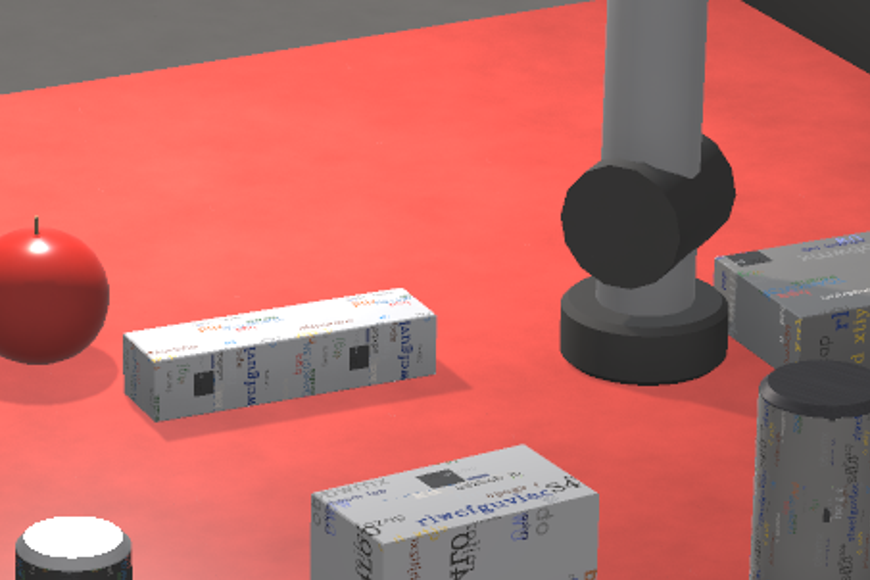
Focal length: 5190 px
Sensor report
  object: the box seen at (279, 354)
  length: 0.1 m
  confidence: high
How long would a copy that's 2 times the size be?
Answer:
0.2 m
